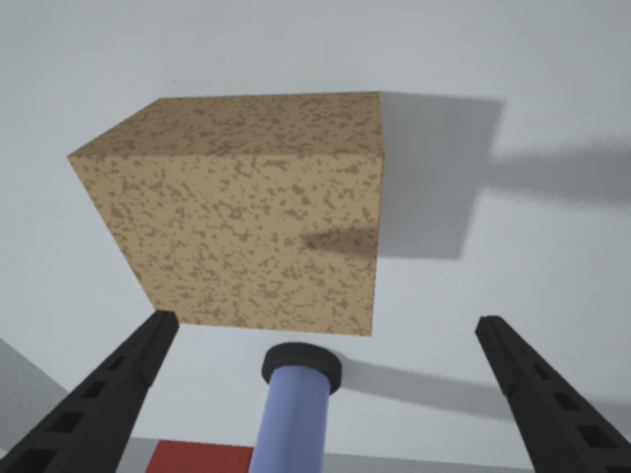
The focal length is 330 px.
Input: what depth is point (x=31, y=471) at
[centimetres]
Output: 7.3
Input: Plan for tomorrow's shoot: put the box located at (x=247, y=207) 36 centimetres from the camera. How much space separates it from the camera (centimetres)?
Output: 14.4
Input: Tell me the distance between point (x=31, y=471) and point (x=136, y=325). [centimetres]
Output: 33.2
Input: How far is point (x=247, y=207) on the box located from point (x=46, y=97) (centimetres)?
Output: 17.5
